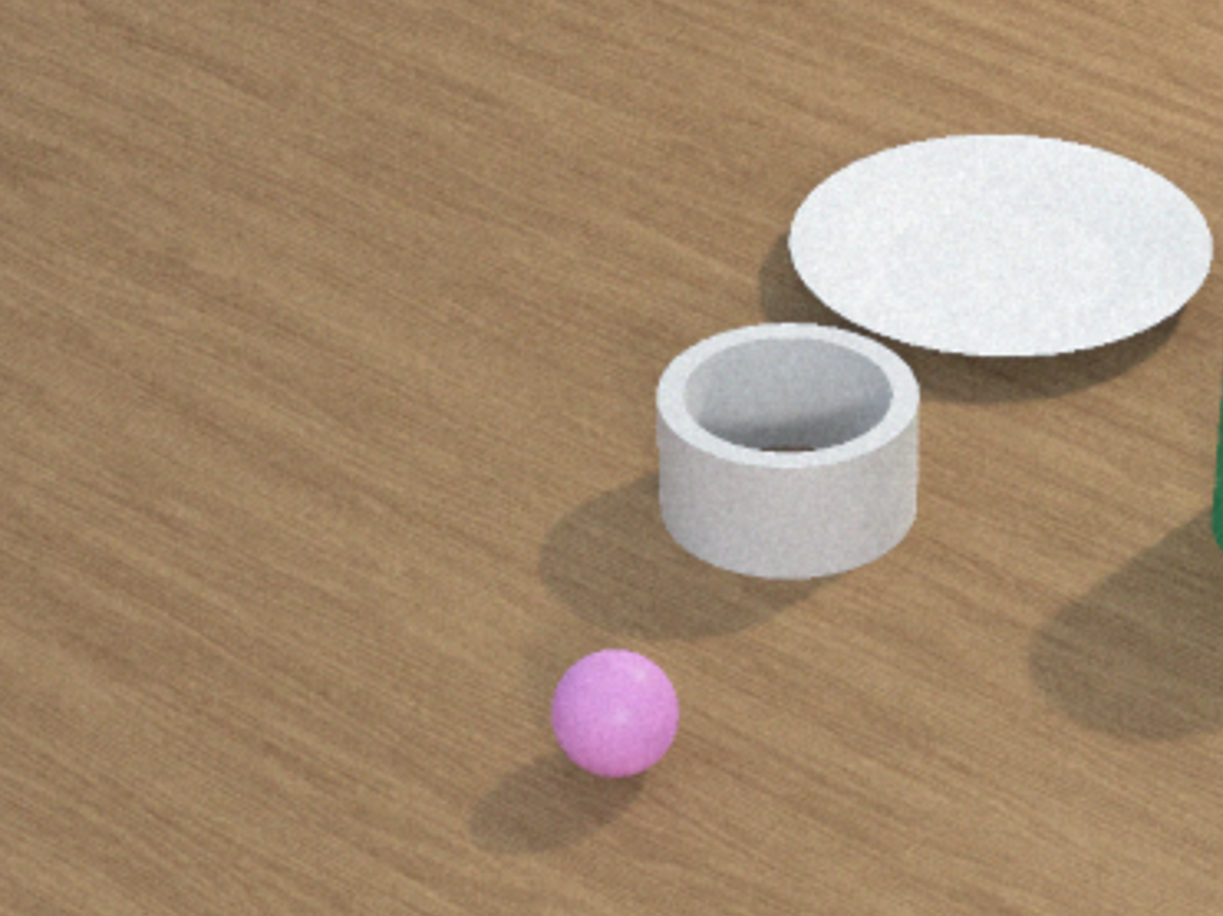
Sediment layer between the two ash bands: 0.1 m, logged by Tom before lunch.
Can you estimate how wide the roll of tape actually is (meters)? Close to 0.1 m.
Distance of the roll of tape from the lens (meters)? I'd say 1.6 m.
